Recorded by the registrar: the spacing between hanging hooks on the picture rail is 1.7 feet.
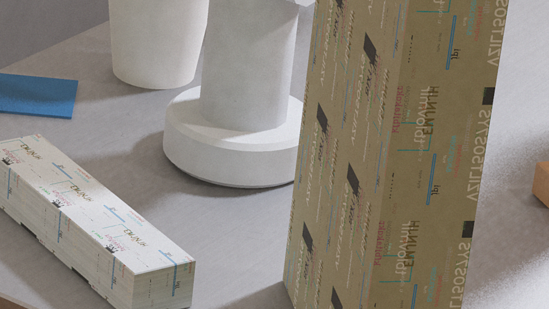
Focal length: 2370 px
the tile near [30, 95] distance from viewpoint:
5.8 feet
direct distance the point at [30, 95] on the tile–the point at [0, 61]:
2 feet
